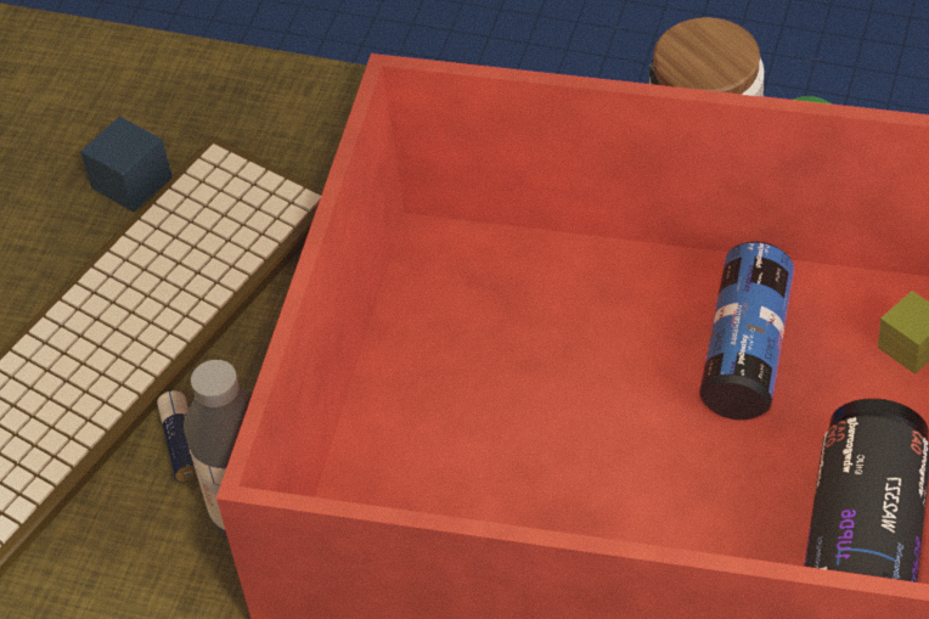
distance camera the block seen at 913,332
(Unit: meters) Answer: Roughly 1.65 metres
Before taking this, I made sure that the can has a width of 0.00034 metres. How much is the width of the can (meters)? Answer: It looks closer to 0.05 metres, so I'd double-check that 0.00034 metres.
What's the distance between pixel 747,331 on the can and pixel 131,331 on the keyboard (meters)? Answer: Roughly 0.47 metres
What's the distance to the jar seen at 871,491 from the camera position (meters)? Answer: Roughly 1.52 metres
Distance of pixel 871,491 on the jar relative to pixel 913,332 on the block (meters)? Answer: Roughly 0.18 metres
